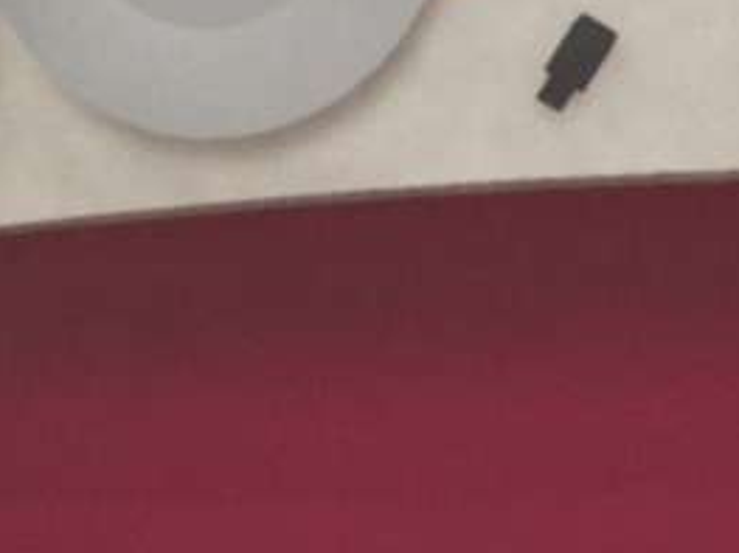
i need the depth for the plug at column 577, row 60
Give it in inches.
Approximately 13.8 inches
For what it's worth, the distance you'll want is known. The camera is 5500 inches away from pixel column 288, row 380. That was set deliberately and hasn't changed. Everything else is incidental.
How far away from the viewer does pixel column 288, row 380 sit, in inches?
I think there's been a mix-up: it looks like 30.2 inches, not 5500 inches.
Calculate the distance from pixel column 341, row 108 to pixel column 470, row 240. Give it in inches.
Approximately 22.4 inches
